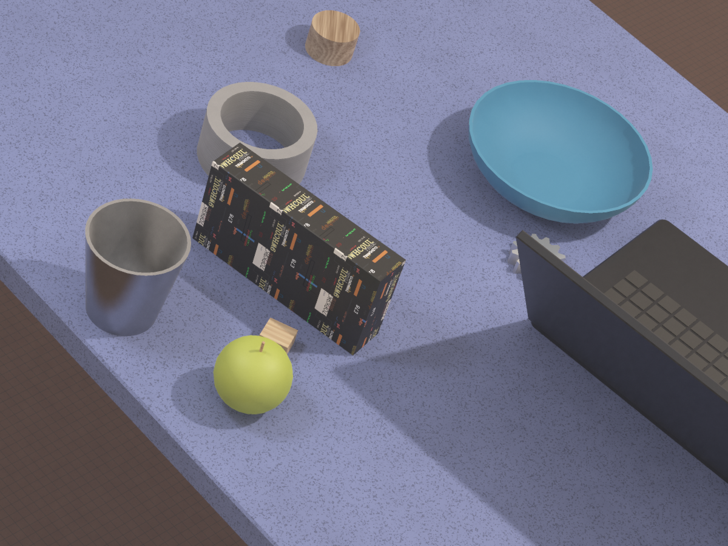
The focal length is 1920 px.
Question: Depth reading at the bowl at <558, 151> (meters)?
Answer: About 1.85 metres.

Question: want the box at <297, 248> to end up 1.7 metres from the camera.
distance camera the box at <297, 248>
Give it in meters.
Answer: About 1.58 metres.

